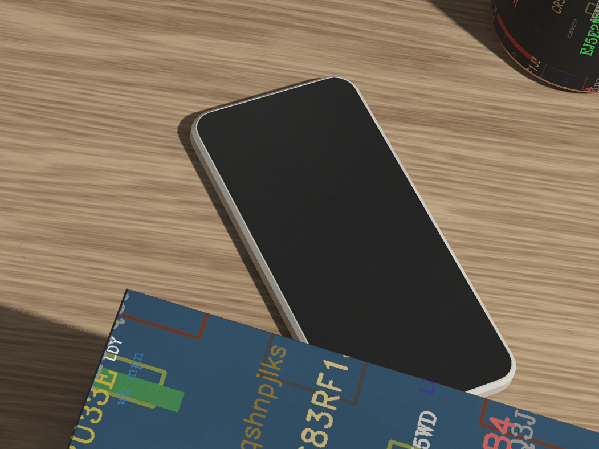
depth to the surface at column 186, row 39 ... 31.5 inches.
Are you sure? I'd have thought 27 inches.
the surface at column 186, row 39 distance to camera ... 31.5 inches.
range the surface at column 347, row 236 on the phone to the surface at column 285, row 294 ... 1.4 inches.
